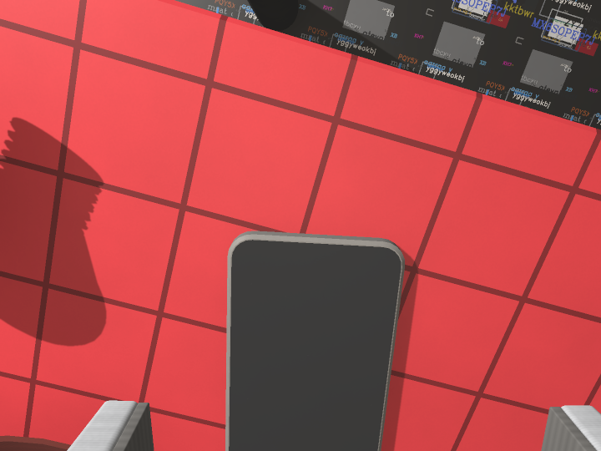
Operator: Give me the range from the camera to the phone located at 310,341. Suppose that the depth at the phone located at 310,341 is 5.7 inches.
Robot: 5.7 inches.
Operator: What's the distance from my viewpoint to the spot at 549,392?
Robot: 6.2 inches.
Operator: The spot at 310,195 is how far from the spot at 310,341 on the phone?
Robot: 1.9 inches.
